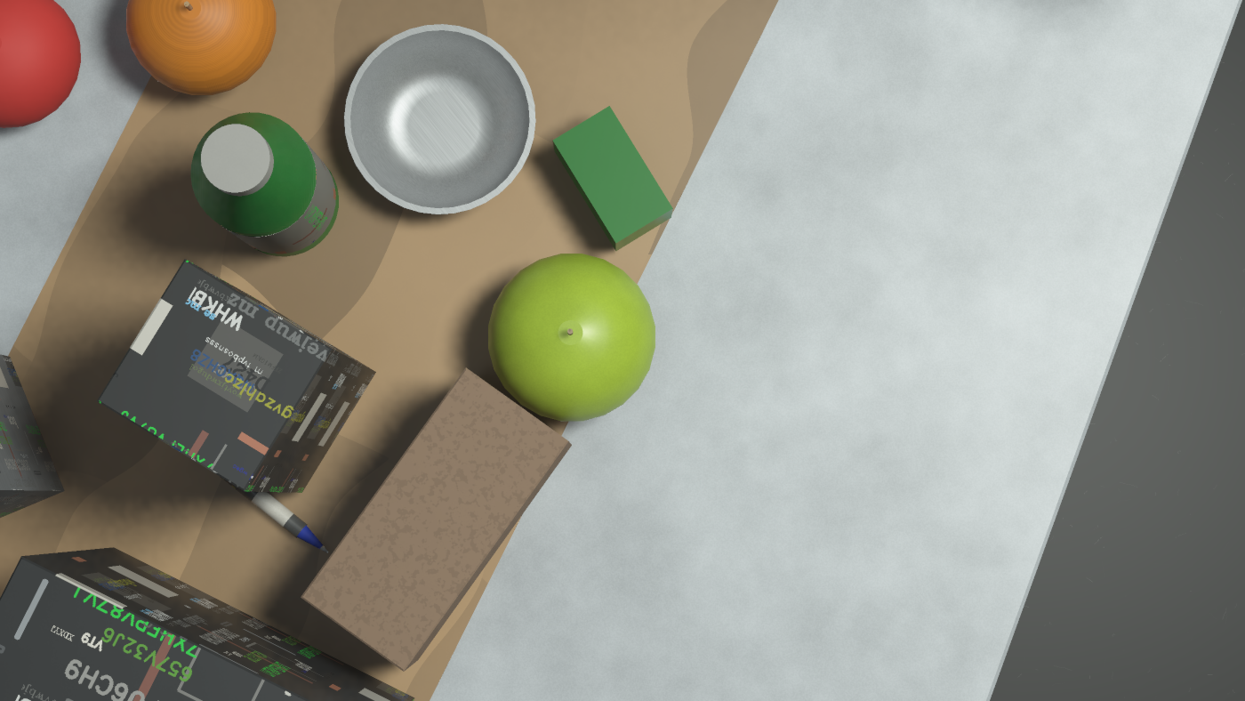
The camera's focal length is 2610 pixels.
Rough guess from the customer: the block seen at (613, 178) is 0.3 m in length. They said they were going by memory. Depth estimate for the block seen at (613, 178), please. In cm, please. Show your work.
Actual size ≈ 6.2 cm
Endpoints: (579, 123), (646, 233)
Size in pixels = √((646 - 579)² + (233 - 123)²) = 129 px
Distance from the camera = focal length × actual size / size in pixels = 2610 × 6.2 / 129 = 125.4 cm
